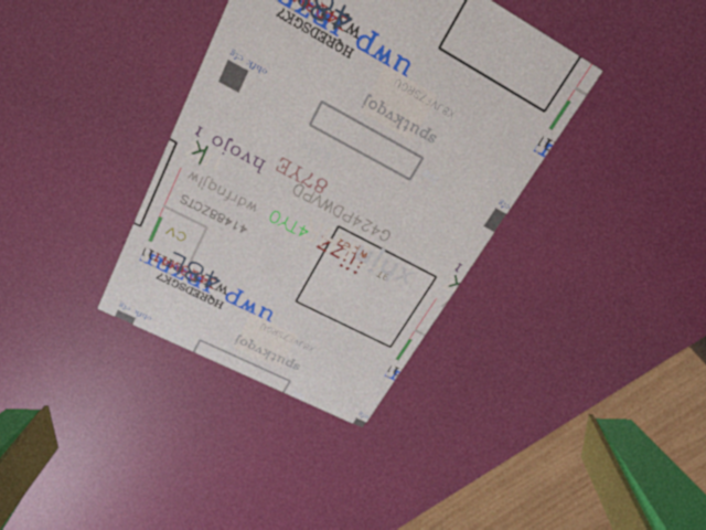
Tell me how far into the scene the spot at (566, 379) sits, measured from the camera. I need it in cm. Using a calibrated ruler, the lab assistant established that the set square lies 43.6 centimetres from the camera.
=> The z-distance from the camera to the spot at (566, 379) is 44.7 cm.
